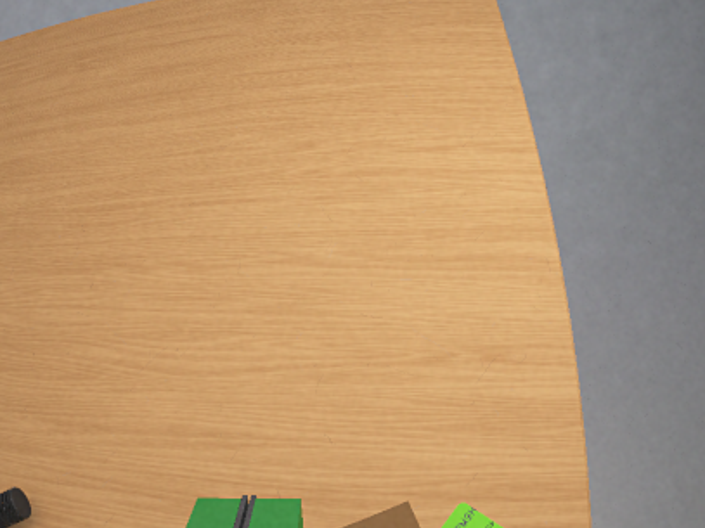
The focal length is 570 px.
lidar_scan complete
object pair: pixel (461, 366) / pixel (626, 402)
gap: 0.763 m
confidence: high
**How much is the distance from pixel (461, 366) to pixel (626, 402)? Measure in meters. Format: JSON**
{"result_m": 0.763}

